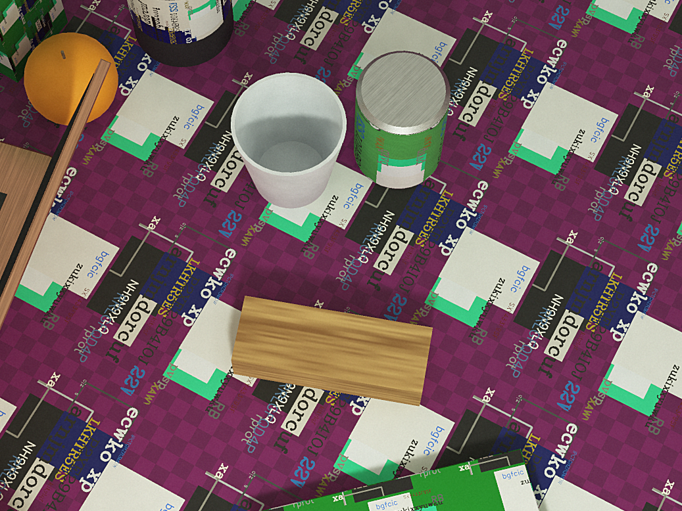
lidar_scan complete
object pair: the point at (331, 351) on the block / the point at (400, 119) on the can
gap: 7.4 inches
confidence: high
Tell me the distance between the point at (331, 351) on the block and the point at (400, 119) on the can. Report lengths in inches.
7.4 inches.
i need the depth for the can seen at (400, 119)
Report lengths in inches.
45.7 inches.
